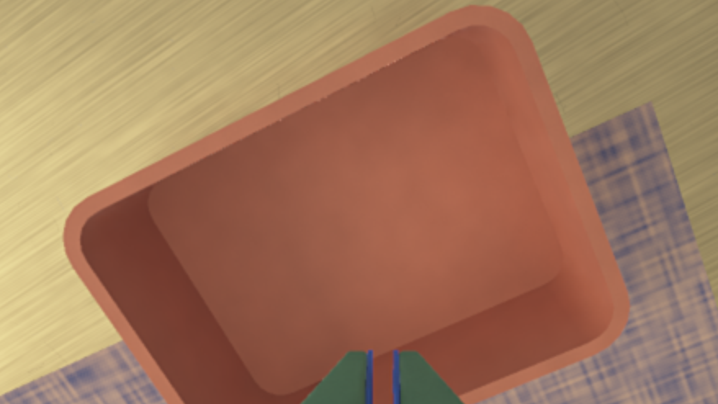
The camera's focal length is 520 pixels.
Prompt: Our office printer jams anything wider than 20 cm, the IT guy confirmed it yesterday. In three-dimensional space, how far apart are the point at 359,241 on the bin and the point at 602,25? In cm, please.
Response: approximately 16.1 cm

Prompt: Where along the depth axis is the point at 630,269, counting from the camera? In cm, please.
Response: approximately 27.6 cm

